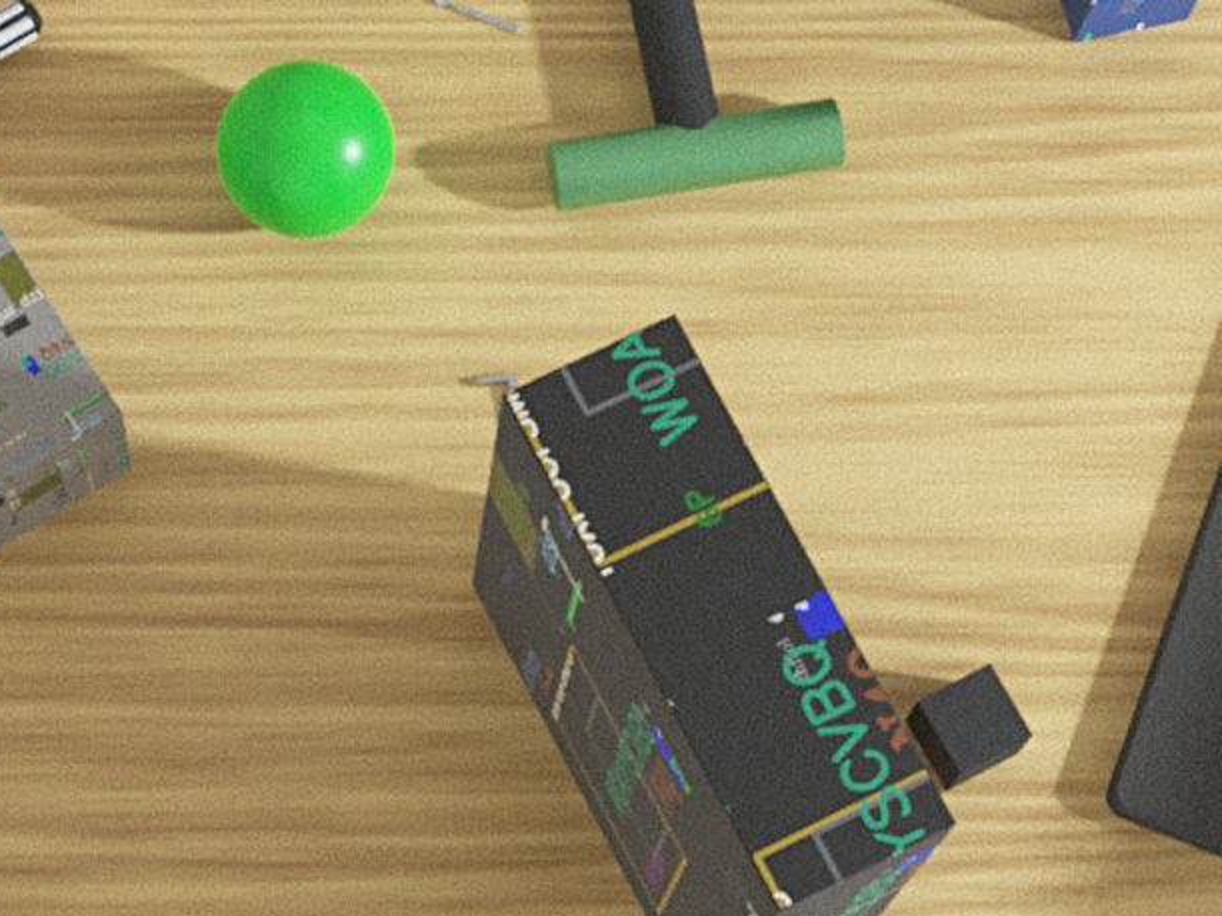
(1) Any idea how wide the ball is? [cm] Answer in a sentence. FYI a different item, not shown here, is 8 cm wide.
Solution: That'd be about 6 cm.
